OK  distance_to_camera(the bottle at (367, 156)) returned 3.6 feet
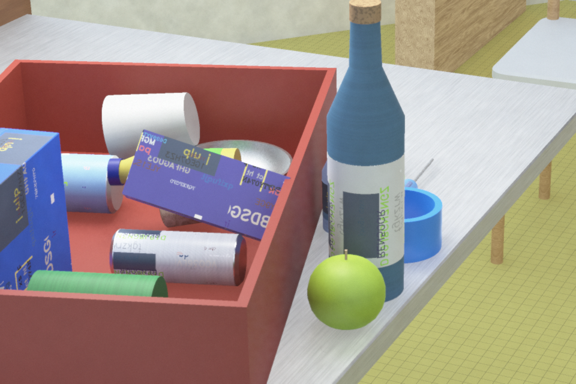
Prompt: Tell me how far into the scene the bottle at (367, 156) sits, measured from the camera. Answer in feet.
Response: 3.6

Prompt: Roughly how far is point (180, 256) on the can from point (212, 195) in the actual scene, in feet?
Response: 0.2

